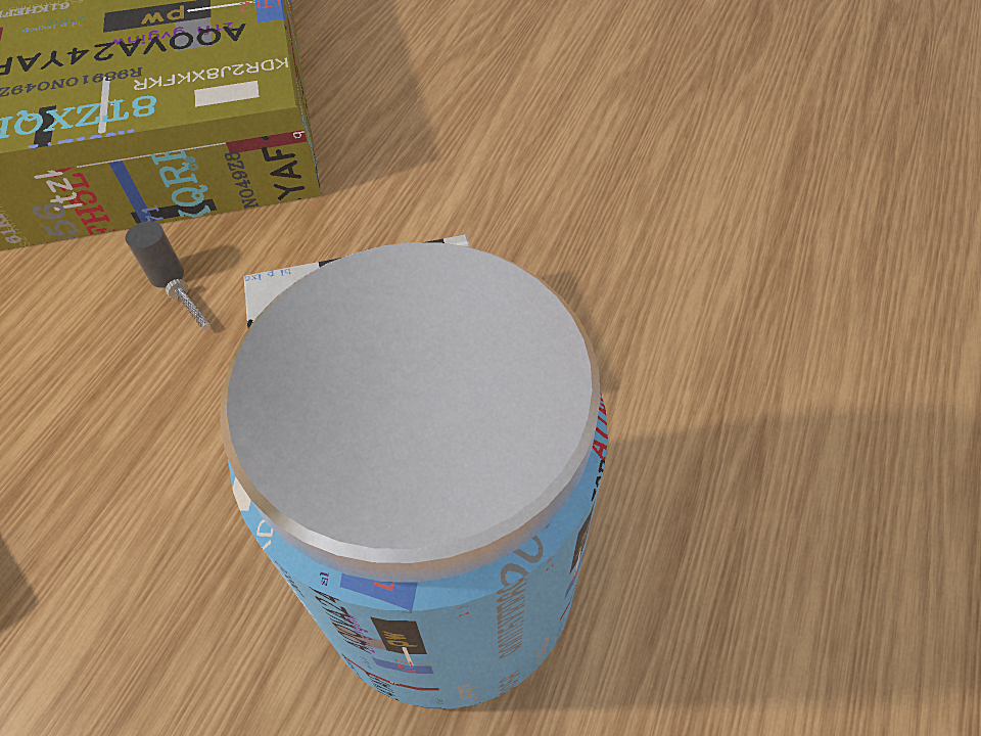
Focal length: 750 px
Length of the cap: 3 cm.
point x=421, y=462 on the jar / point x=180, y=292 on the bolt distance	25 cm
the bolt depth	36 cm
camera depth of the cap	36 cm
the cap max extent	3 cm
